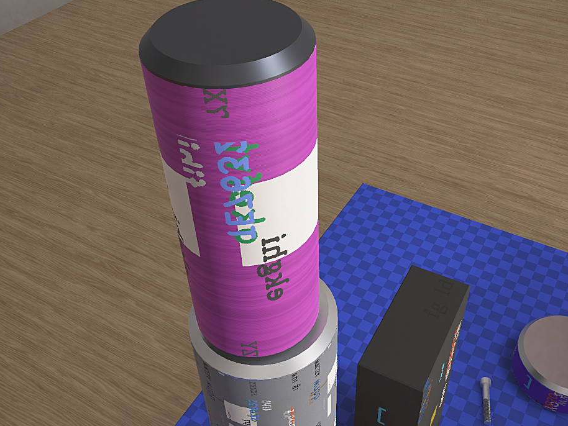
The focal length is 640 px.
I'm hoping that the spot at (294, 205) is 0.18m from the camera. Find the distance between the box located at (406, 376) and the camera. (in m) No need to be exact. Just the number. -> 0.37
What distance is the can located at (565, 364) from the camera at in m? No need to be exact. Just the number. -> 0.53
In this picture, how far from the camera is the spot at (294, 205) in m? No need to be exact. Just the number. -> 0.21
